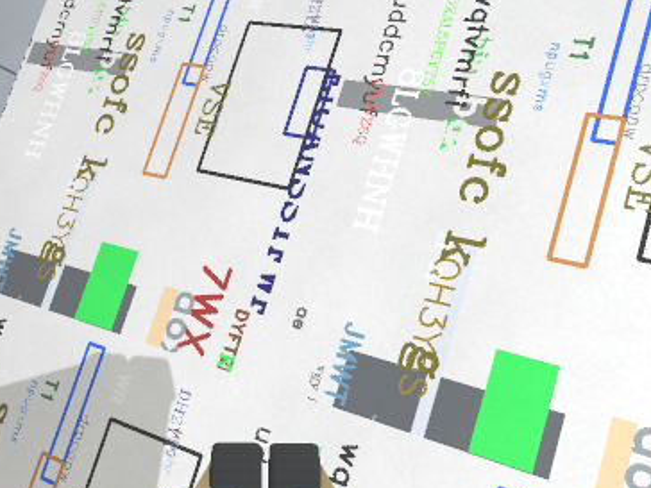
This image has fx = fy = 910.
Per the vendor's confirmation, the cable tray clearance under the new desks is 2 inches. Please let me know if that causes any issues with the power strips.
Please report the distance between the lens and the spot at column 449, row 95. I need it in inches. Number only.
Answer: 7
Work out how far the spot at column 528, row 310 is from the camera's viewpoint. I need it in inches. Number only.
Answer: 6.3
